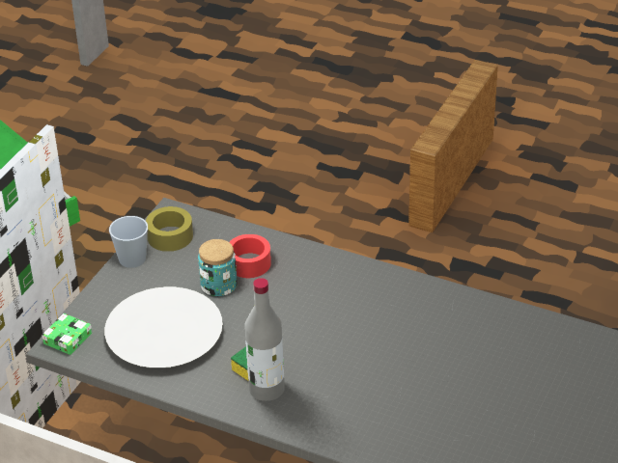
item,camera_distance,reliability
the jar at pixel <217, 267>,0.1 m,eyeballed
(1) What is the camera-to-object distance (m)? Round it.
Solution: 3.5 m.
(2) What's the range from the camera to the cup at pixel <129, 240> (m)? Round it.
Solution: 3.5 m.
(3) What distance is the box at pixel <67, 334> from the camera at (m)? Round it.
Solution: 3.4 m.
